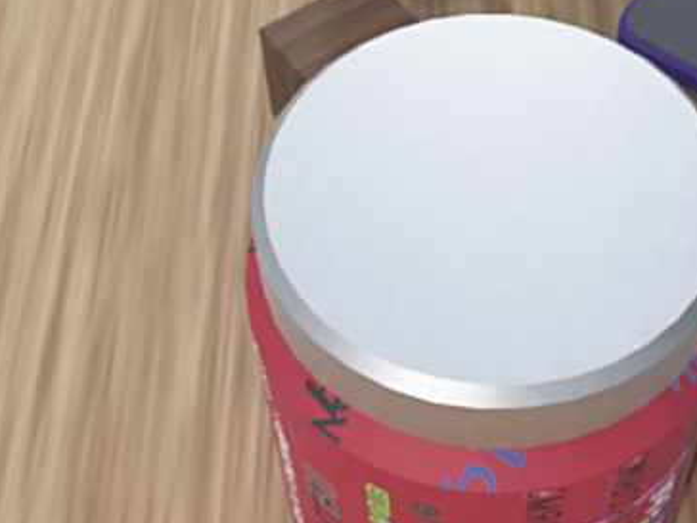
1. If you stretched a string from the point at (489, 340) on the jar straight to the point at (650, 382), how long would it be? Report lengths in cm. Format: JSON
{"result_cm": 2.2}
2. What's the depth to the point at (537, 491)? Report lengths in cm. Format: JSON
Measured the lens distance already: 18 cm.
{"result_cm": 18}
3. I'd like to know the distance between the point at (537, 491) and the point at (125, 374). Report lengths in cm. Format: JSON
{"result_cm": 14.4}
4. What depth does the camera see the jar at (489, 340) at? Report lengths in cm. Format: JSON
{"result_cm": 17}
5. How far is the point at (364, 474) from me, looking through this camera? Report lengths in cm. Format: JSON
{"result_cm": 18.7}
